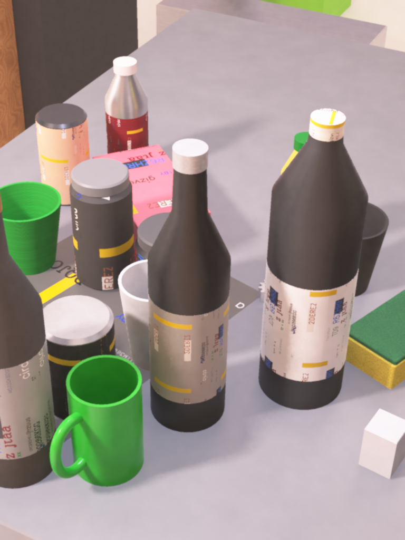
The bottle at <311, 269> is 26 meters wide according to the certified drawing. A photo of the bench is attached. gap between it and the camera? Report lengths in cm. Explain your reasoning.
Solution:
26 meters can't be right, so I'll go by the picture.
Physical size ≈ 8.6 cm
Endpoints: (267, 252), (358, 265)
Size in the image = √((358 − 267)² + (265 − 252)²) = 92 px
Focal length ≈ 950 px
Distance from the camera = focal length × physical size ÷ size in the image = 950 × 8.6 ÷ 92 = 88.8 cm
